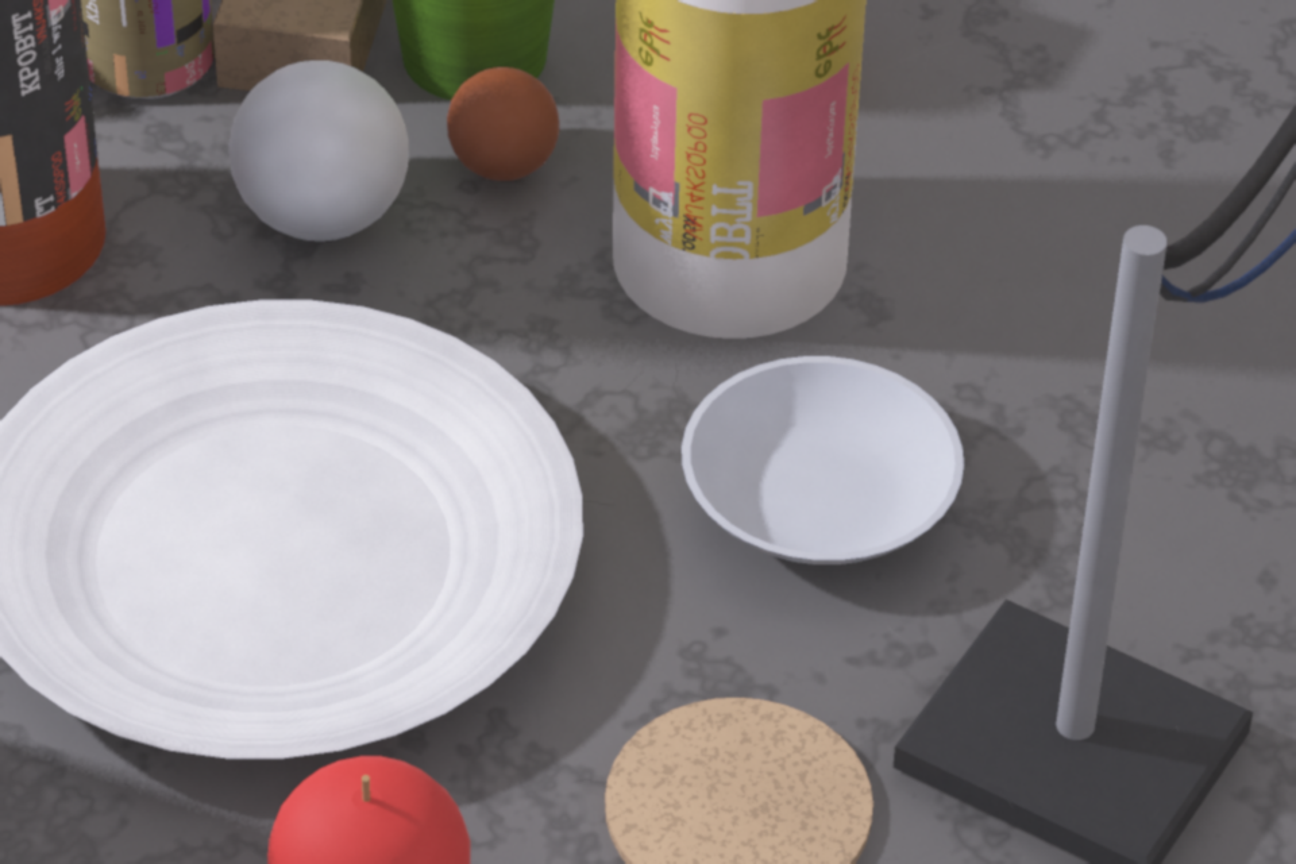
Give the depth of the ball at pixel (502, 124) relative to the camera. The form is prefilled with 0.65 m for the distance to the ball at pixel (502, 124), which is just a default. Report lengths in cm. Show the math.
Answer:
Physical size: about 4.2 cm
Opposite edges: (447, 124), (558, 124)
Apparent size = 558 - 447 = 111 px
Focal length: about 4050 px
Distance = focal length * physical size / apparent size = 4050 * 4.2 / 111 = 153.2 cm
